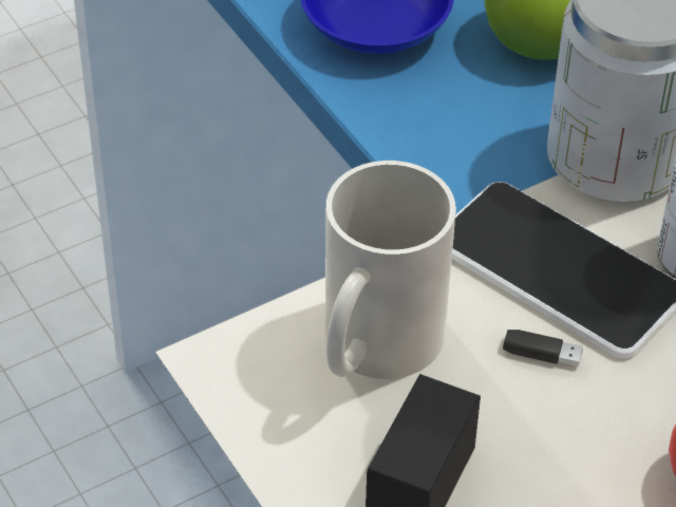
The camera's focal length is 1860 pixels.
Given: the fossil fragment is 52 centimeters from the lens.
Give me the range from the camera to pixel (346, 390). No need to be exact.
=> Approx. 104 centimeters.
